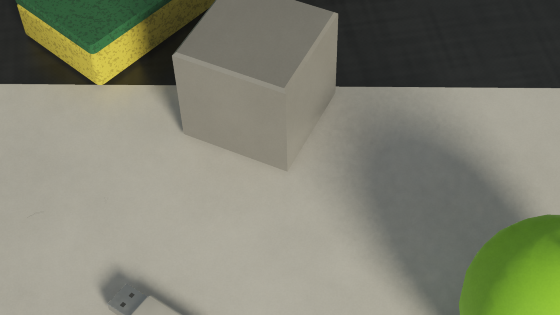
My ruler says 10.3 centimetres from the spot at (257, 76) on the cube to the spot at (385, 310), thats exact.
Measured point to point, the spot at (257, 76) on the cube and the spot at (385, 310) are 10.3 centimetres apart.
